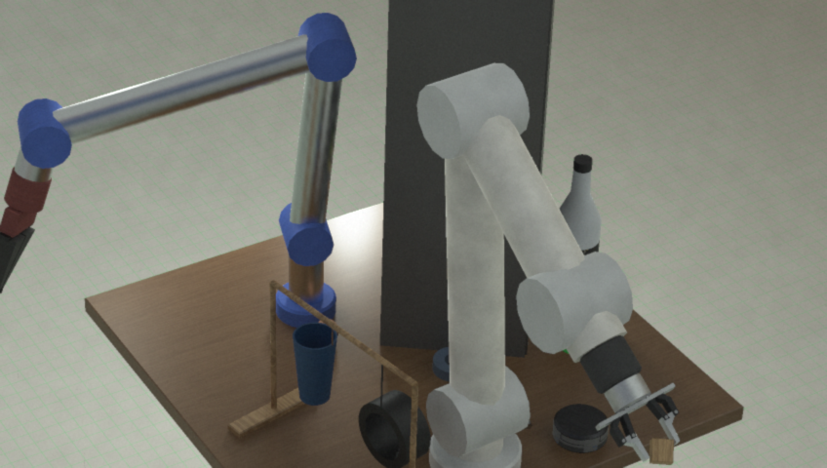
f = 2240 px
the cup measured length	0.12 m
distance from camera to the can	3.43 m
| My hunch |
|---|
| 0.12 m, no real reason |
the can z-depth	3.43 m
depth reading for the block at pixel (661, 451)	2.96 m
